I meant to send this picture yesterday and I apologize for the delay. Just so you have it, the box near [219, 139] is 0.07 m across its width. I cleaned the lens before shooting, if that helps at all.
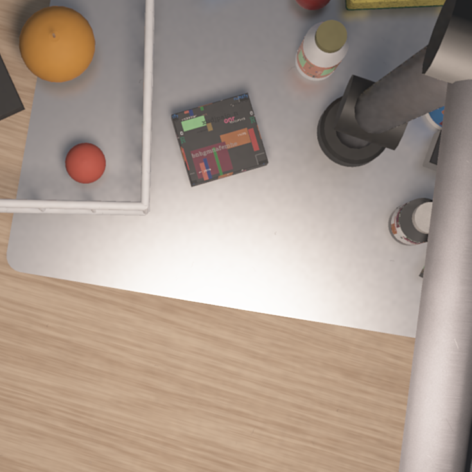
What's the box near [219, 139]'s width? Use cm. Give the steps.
Actual size: about 7.0 cm (your figure)
No estimate is needed, so the answer is 7.0 cm.
